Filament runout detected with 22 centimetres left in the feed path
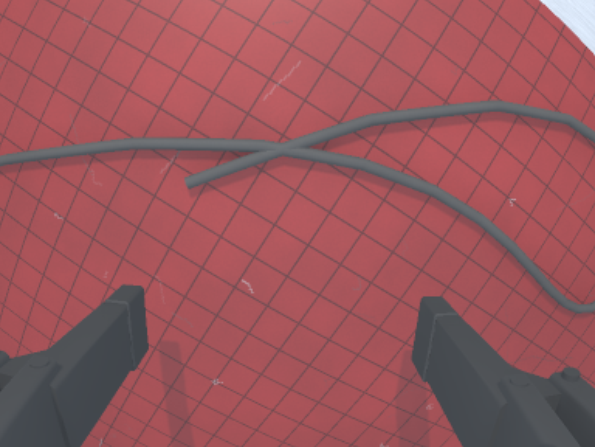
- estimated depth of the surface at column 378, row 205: 15.3 centimetres
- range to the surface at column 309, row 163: 14.9 centimetres
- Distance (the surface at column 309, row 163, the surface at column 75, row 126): 9.3 centimetres
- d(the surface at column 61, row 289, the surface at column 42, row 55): 10 centimetres
